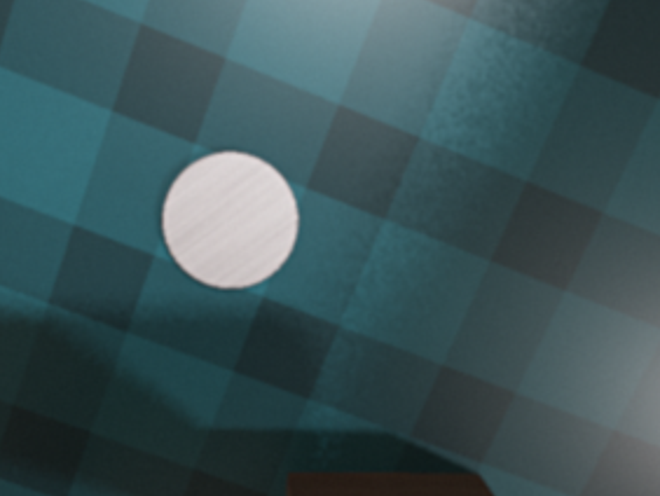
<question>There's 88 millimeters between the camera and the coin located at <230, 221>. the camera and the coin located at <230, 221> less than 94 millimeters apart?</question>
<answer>yes</answer>
